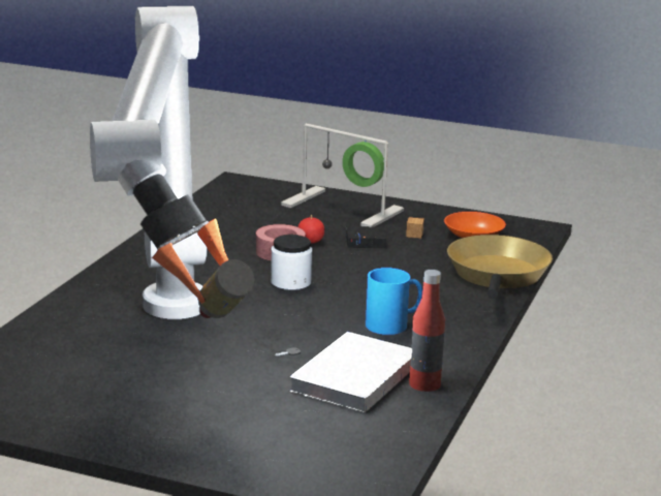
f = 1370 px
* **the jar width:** 0.09 m
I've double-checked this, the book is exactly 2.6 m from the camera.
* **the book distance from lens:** 2.6 m
